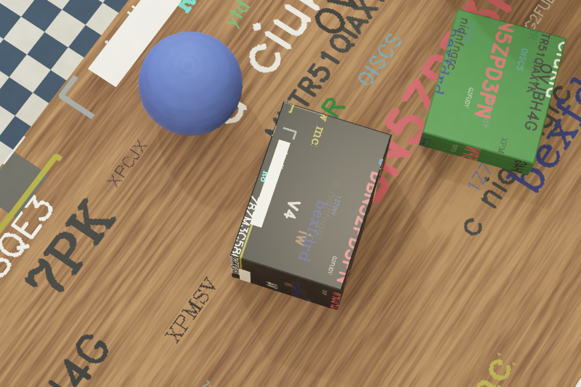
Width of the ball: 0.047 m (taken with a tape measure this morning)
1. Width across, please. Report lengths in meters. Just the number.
0.047
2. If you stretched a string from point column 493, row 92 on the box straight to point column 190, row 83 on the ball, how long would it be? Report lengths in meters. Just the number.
0.142
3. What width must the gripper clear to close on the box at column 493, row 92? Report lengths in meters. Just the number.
0.053
